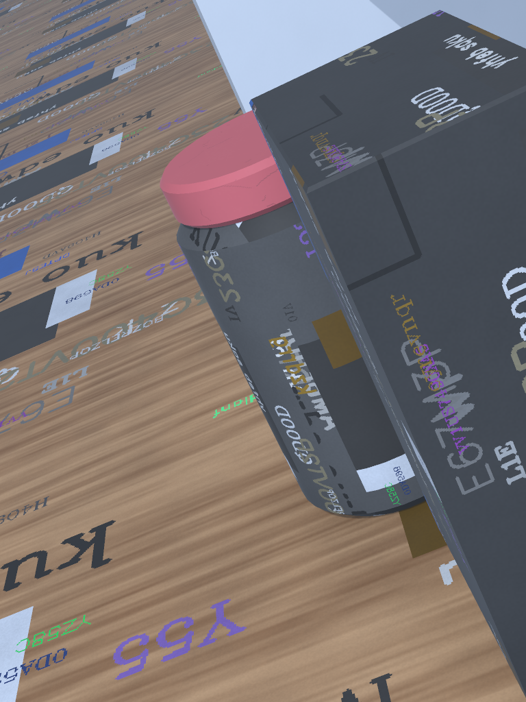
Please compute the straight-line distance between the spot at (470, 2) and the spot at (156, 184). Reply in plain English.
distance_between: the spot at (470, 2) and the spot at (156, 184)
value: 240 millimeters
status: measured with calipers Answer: Between the spot at (470, 2) and the spot at (156, 184), the distance is 240 millimeters.
